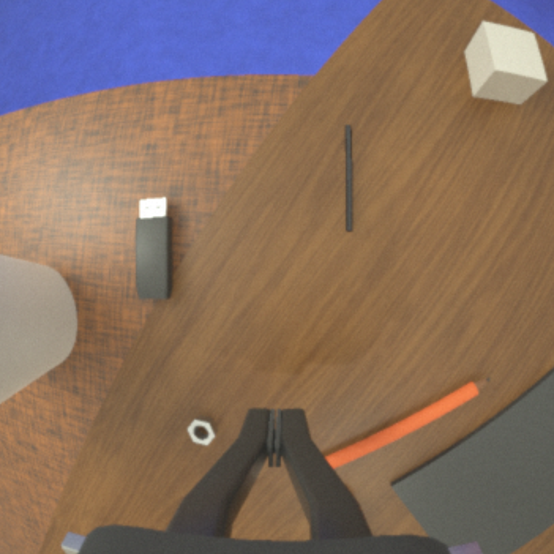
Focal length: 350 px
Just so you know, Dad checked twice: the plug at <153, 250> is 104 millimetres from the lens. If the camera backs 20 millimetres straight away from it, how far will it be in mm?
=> 124 millimetres.
